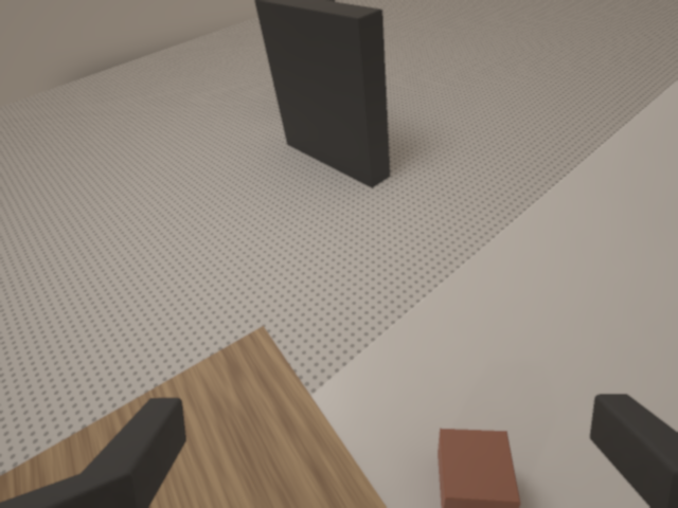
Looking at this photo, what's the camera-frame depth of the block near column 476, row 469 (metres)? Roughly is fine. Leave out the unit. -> 0.2
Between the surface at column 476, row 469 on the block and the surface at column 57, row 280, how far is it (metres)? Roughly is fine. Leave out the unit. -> 2.03
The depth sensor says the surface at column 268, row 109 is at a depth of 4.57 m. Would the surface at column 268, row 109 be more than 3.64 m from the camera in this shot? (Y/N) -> Y
